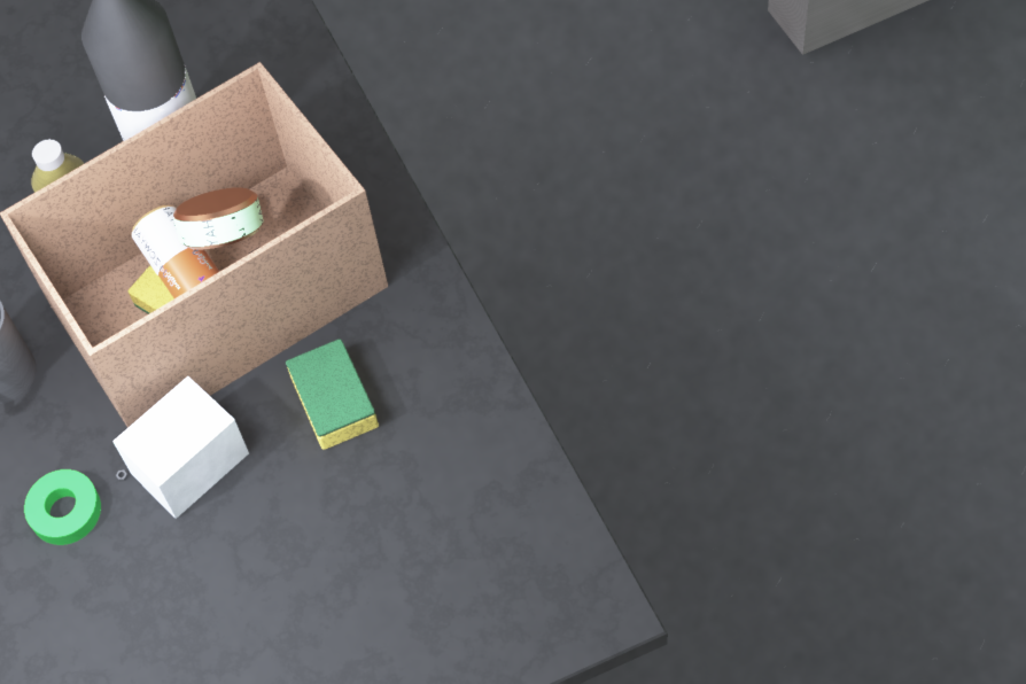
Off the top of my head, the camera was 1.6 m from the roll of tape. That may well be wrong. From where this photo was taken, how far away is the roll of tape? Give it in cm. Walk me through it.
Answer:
True size ~ 7.1 cm
Endpoints: (36, 533), (89, 480)
Apparent size = sqrt((89 - 36)**2 + (533 - 480)**2) = 75 px
Focal length ~ 1730 px
Distance from the camera = focal length * true size / apparent size = 1730 * 7.1 / 75 = 163.8 cm
